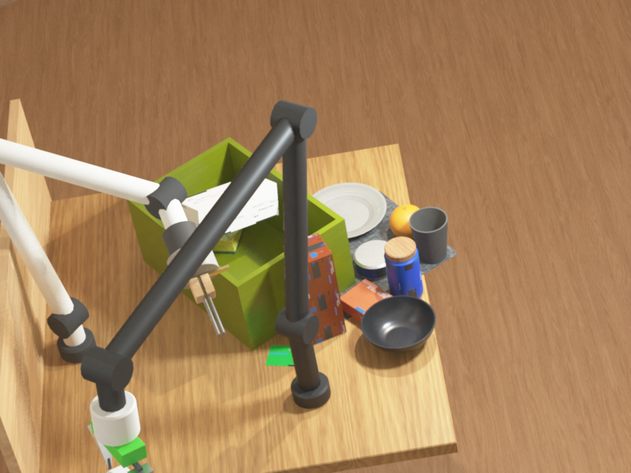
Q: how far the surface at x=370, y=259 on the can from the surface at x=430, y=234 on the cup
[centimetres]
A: 14 centimetres
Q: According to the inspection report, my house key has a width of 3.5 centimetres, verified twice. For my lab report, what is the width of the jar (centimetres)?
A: 7 centimetres
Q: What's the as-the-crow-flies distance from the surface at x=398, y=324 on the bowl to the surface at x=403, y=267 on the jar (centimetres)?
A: 11 centimetres
